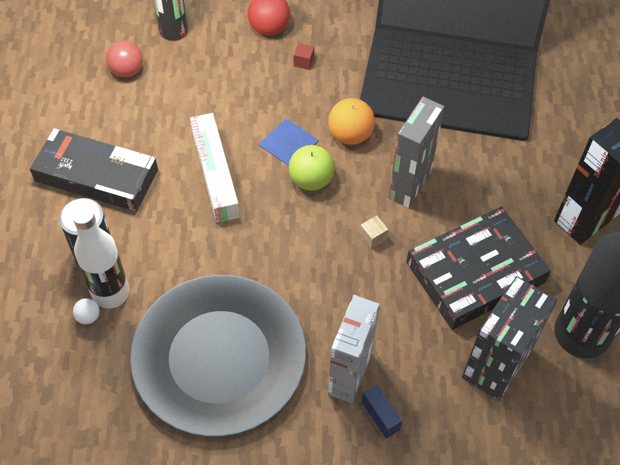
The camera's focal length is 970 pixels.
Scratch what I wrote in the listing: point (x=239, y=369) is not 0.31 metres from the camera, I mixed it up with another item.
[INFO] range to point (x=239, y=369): 1.46 metres.
